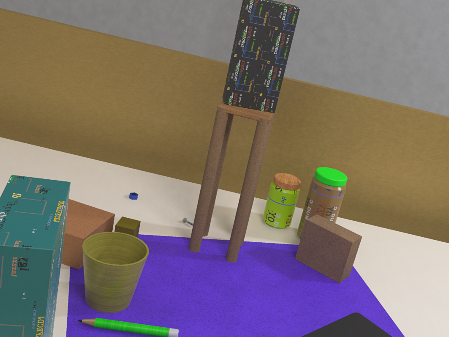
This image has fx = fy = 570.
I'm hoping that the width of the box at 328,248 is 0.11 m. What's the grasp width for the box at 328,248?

0.104 m

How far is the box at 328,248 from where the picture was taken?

1.025 m

